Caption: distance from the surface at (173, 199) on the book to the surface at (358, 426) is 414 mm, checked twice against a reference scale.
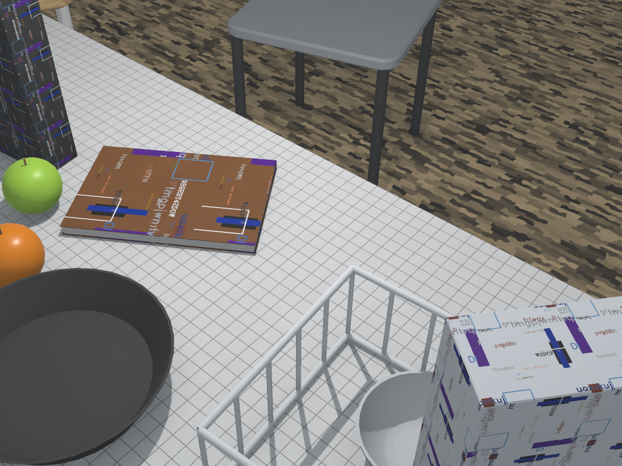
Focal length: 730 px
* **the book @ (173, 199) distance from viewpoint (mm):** 942
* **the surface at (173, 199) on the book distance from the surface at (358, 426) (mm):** 414
